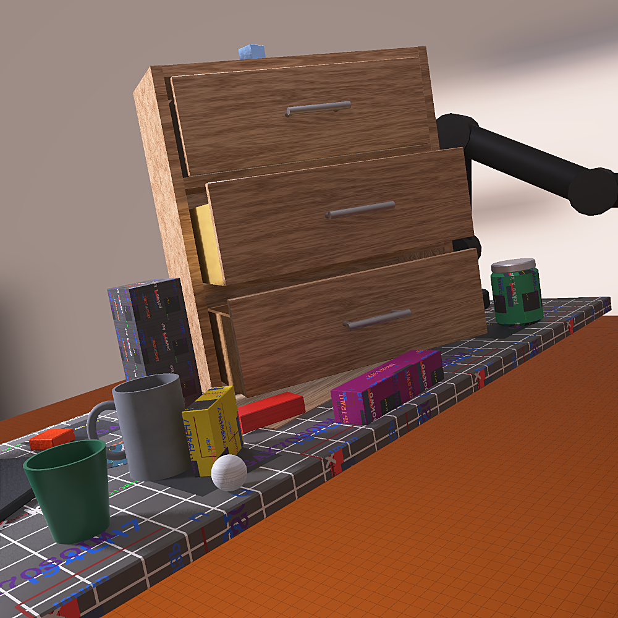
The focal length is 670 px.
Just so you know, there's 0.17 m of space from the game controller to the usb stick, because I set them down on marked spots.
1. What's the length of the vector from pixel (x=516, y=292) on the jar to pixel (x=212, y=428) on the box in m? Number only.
0.665
